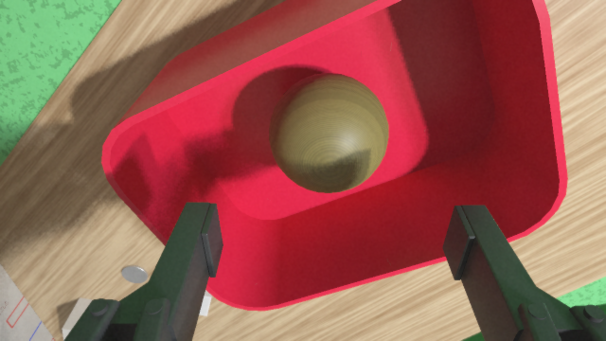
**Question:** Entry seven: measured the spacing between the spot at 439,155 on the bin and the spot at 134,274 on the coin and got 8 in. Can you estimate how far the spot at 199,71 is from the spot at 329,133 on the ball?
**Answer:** Approximately 1.9 in.

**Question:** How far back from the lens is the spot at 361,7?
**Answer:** Approximately 4.3 in.

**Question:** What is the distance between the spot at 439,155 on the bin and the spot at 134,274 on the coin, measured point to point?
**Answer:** 8 in.

